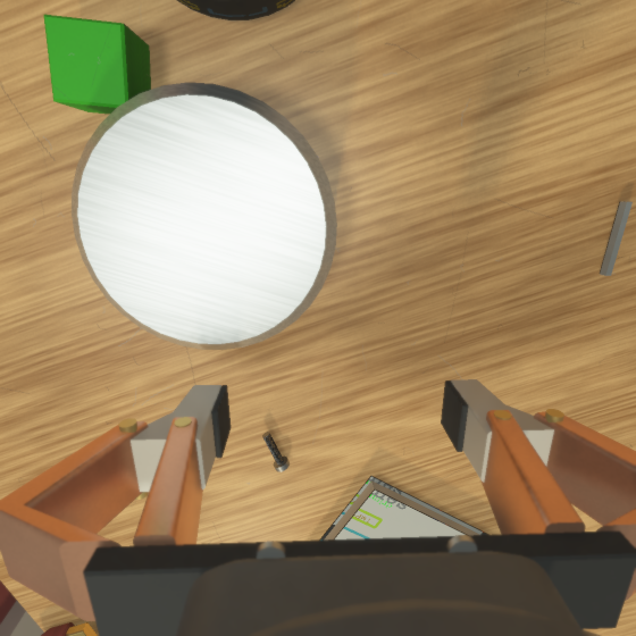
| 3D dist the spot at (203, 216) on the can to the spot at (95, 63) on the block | 55mm |
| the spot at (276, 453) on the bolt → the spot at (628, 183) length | 190mm |
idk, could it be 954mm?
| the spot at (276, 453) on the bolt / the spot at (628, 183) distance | 190mm |
